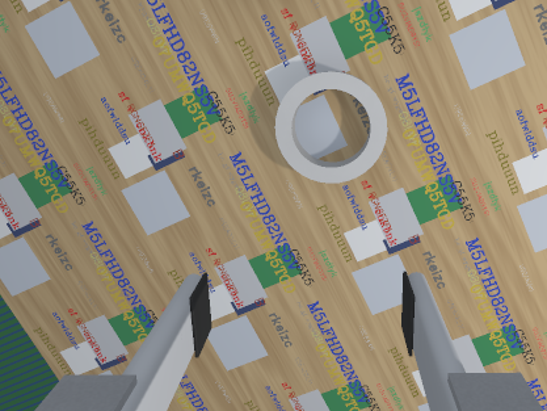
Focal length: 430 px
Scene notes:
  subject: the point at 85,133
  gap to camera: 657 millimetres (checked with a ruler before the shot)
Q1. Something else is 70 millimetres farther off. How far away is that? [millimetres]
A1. 727 millimetres

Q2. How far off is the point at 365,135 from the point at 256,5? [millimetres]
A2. 229 millimetres

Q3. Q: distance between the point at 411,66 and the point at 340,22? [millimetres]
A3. 112 millimetres

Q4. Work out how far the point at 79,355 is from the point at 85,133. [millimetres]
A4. 380 millimetres

